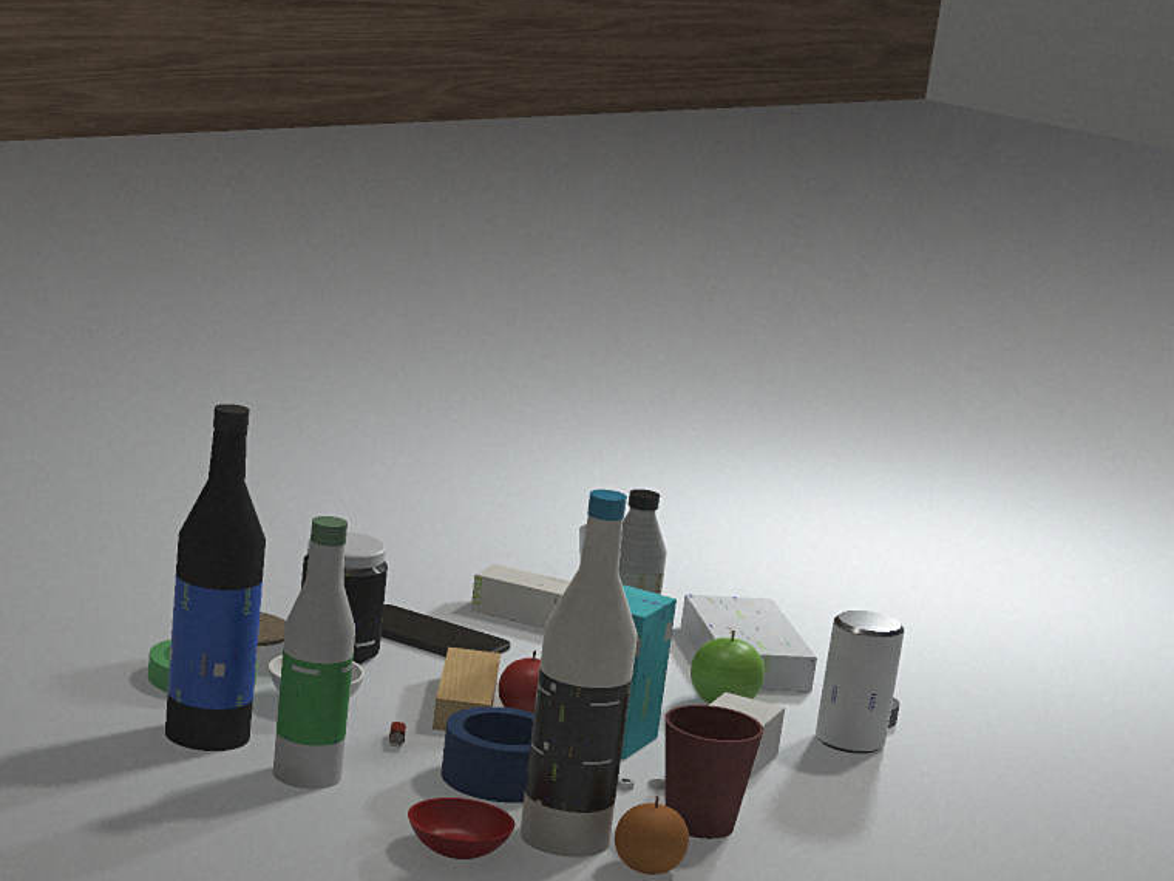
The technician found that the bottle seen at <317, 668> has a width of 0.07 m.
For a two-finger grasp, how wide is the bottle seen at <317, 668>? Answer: 0.07 m
